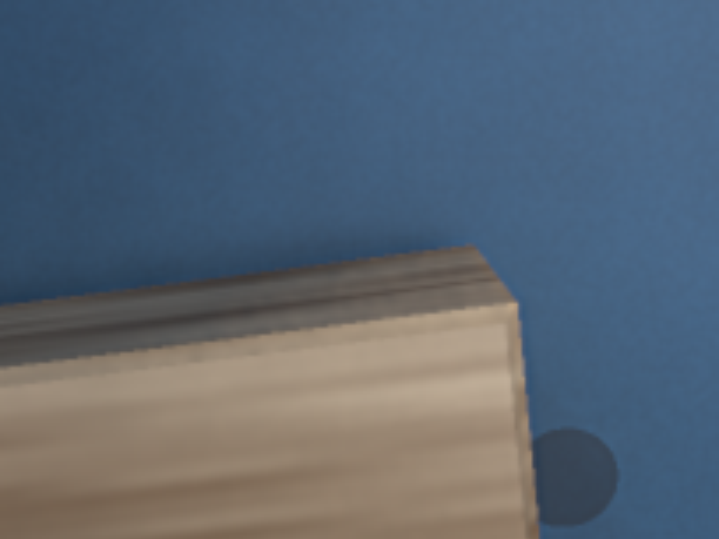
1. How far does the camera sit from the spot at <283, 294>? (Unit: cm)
11.1 centimeters.
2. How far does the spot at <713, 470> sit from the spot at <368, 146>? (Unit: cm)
4.4 centimeters.
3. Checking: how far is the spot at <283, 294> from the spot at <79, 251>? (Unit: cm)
2.2 centimeters.
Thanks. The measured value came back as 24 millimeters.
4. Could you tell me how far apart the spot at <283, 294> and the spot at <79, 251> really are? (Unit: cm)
2.4 centimeters.
